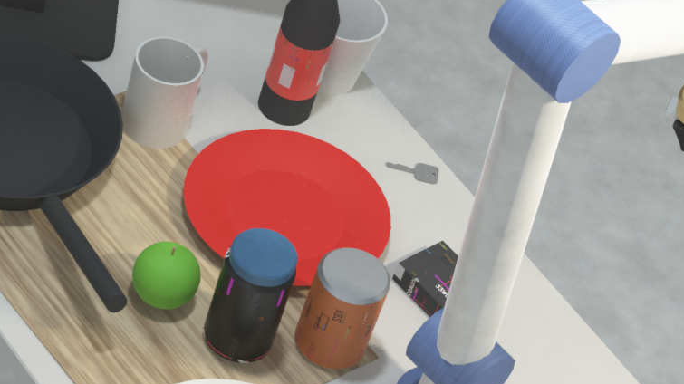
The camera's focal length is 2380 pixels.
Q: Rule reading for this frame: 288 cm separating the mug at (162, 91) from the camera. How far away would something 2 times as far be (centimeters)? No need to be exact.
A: 576 cm
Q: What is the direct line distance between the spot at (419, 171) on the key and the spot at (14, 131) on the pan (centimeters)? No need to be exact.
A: around 52 cm
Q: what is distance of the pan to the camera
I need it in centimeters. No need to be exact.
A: around 292 cm
